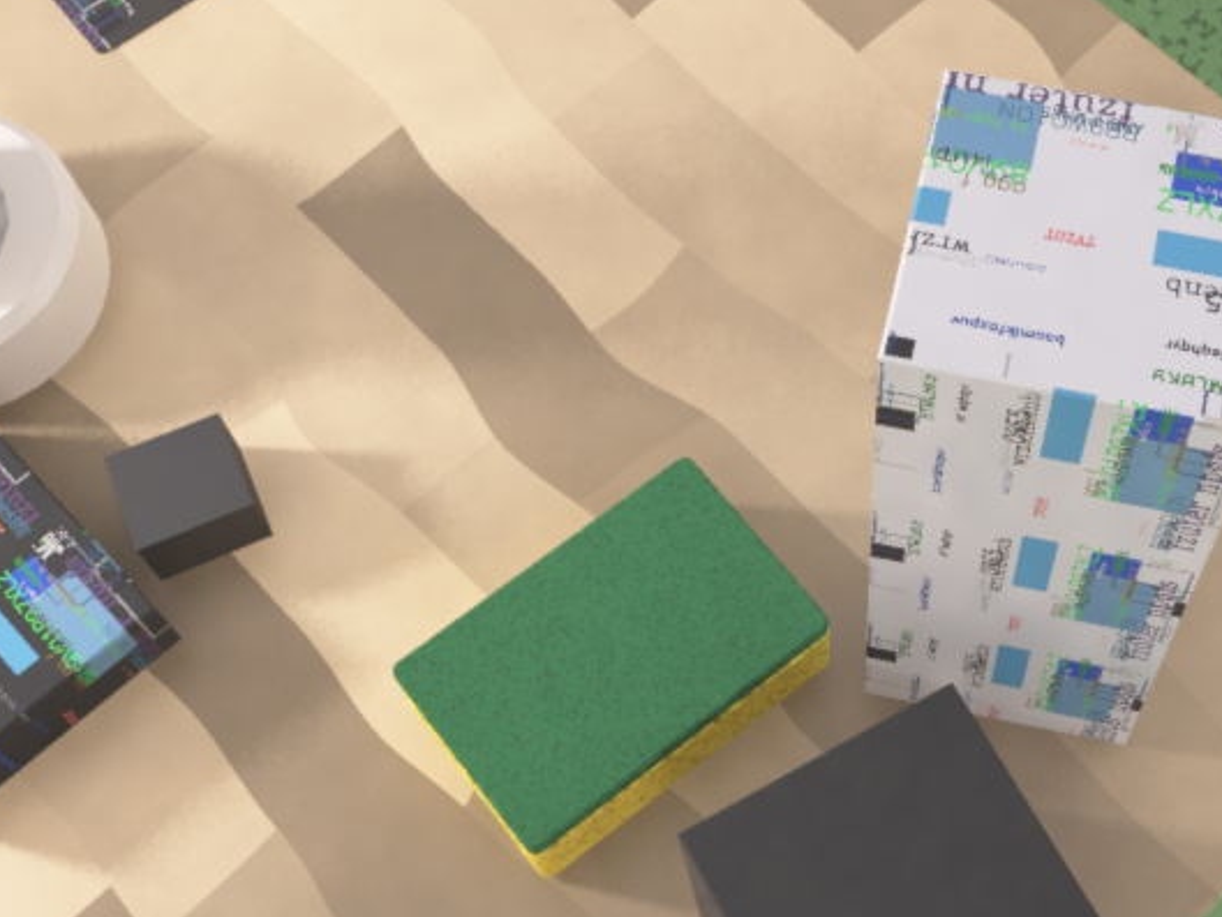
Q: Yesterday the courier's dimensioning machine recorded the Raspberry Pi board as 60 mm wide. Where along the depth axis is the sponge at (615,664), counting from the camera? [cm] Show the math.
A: Physical size ≈ 6.7 cm
Opposite edges: (541, 560), (697, 763)
Size in the image = √((697 − 541)² + (763 − 560)²) = 256 px
Focal length ≈ 2050 px
Depth = focal length × physical size ÷ size in the image = 2050 × 6.7 ÷ 256 = 53.7 cm
